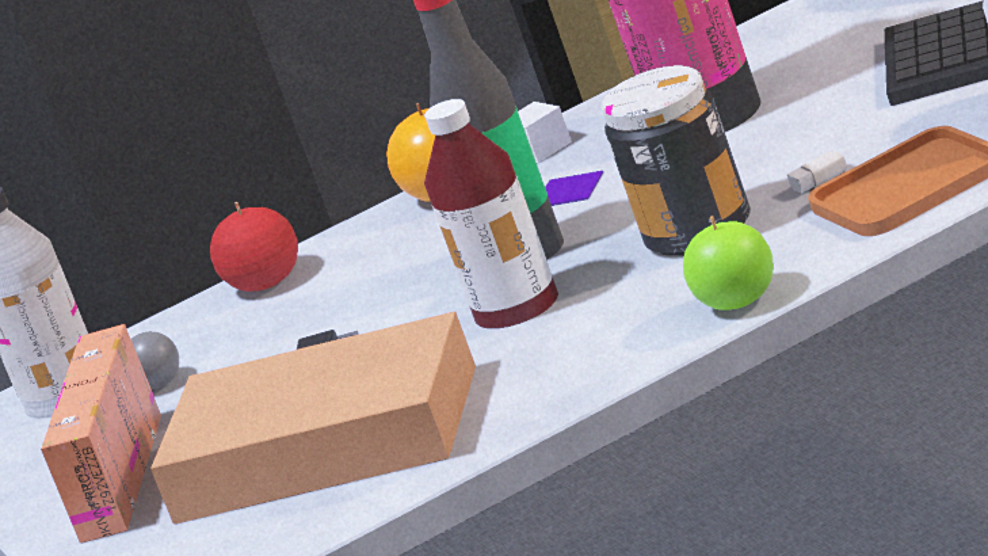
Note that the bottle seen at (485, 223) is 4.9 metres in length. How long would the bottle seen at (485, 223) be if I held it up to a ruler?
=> Roughly 0.17 metres. The 4.9 metres figure must have the wrong number or unit.
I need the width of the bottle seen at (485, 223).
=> ~0.06 metres
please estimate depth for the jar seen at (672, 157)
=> ~3.3 metres
